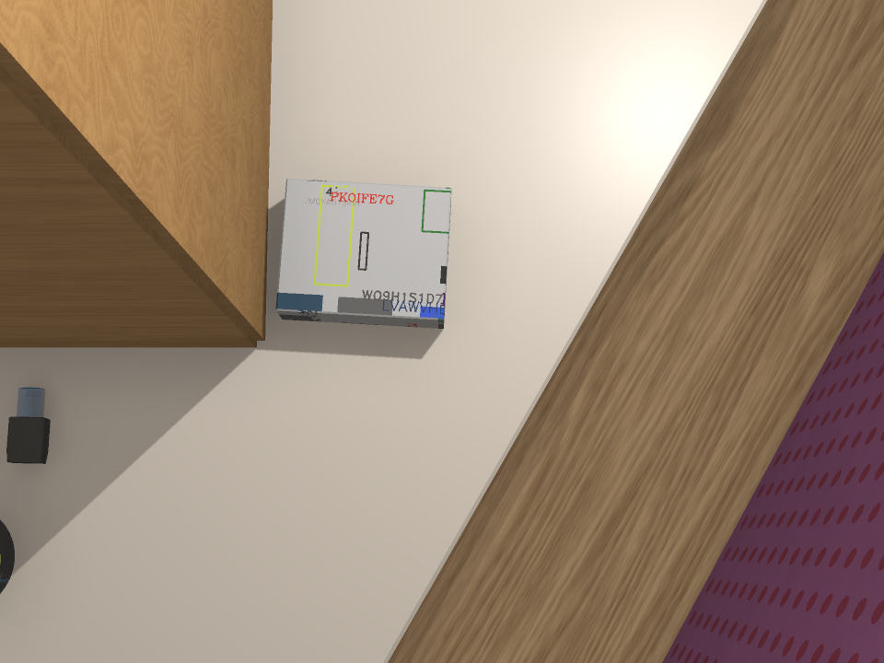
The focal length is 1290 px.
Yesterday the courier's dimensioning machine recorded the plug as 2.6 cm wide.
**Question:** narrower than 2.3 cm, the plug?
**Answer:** no

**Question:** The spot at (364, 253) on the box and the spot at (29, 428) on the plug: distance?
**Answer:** 24.4 cm

